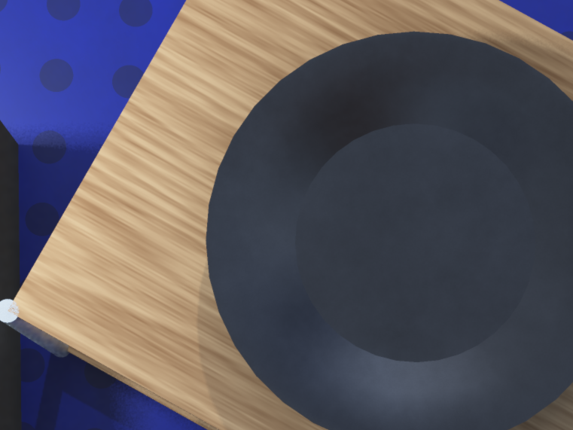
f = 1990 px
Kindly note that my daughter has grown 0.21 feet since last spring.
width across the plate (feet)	0.8
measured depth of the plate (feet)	4
